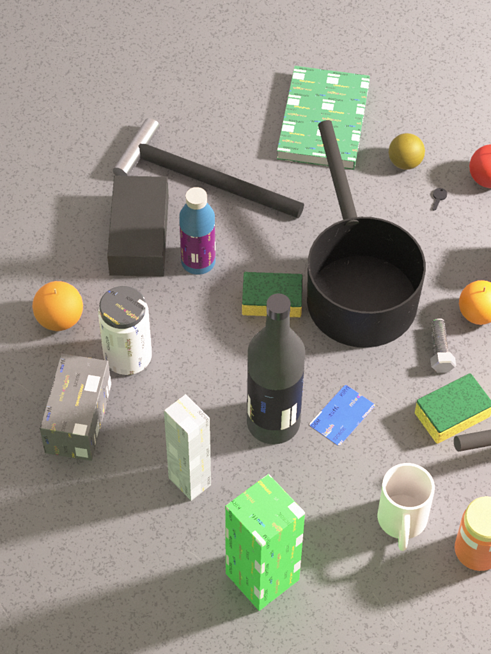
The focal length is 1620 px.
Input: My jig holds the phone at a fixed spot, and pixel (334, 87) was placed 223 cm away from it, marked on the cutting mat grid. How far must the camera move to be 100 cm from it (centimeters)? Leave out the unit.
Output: 123
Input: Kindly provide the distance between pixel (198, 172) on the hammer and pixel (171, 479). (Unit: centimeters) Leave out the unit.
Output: 45
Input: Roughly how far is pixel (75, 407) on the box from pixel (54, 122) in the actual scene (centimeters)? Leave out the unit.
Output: 49
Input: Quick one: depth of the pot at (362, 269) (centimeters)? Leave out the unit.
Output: 208
